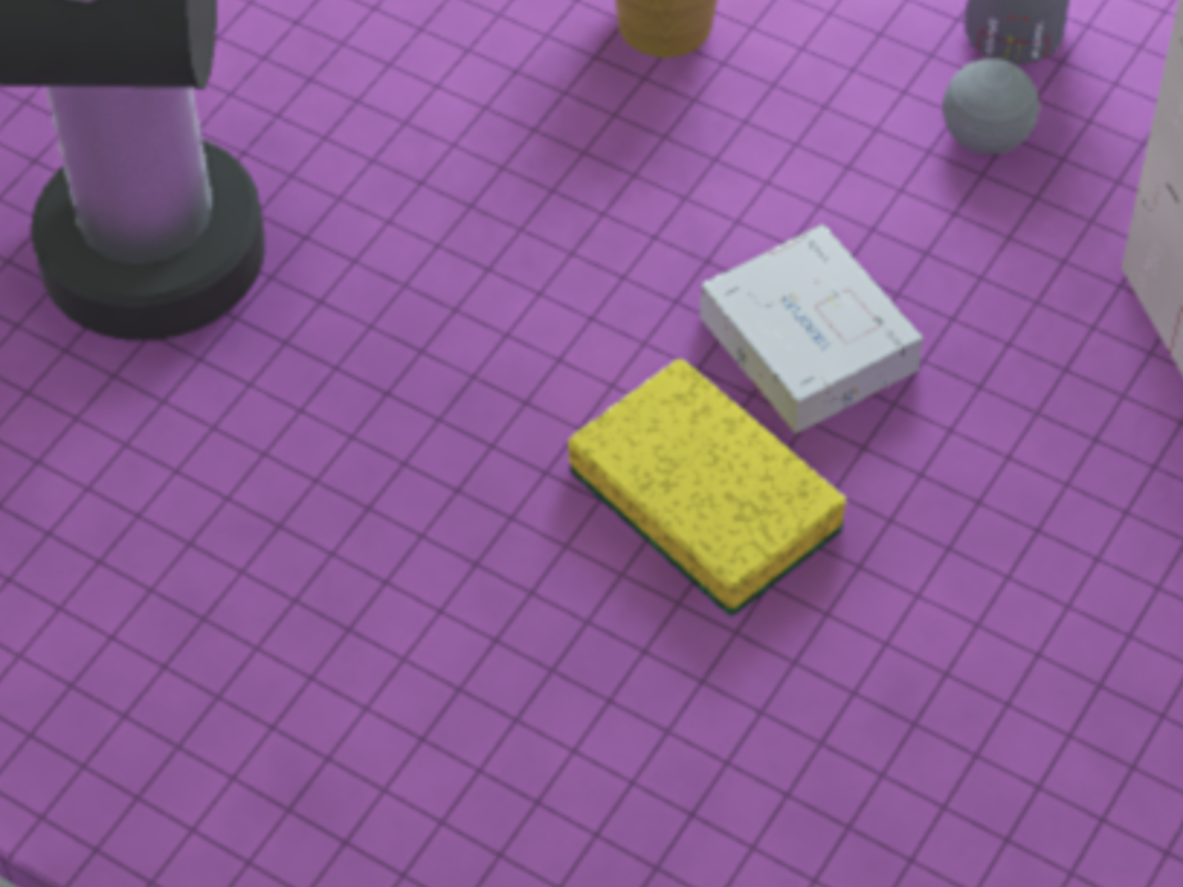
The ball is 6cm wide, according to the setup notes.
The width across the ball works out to 6cm.
